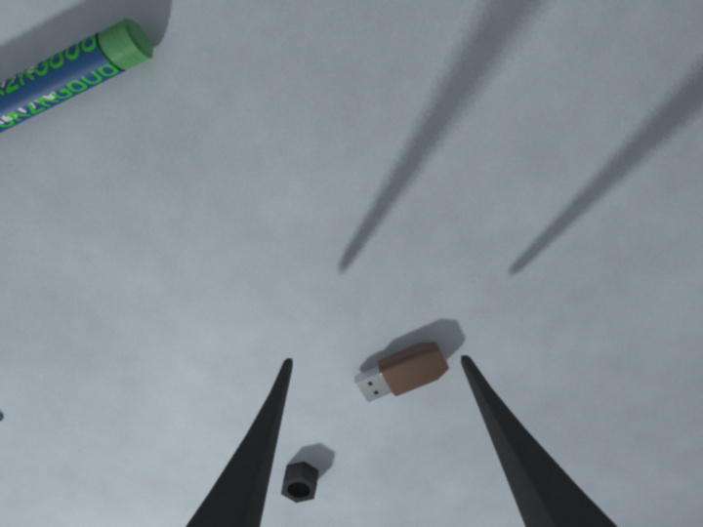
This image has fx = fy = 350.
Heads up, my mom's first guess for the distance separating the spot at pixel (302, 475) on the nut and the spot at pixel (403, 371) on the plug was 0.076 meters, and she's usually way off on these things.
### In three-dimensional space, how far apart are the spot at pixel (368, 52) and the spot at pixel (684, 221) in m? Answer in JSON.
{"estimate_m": 0.122}

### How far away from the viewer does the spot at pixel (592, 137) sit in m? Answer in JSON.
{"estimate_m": 0.113}

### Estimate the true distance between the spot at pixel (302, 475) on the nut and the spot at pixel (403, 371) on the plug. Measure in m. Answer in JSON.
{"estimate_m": 0.075}

